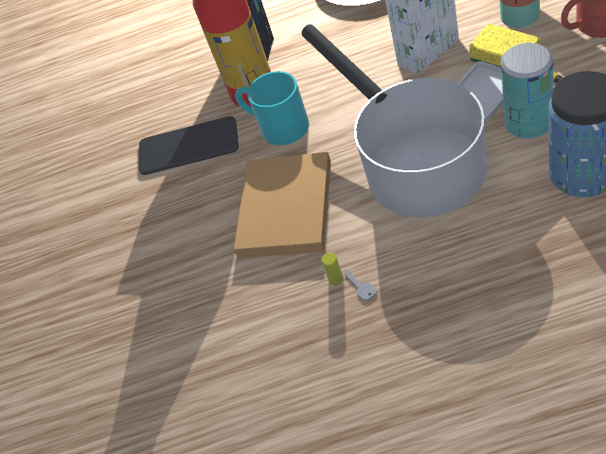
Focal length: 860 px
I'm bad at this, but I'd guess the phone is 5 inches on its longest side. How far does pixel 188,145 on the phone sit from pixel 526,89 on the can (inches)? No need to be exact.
20 inches

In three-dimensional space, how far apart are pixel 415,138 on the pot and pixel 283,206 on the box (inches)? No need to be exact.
9 inches

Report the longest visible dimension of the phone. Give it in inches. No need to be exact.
6 inches

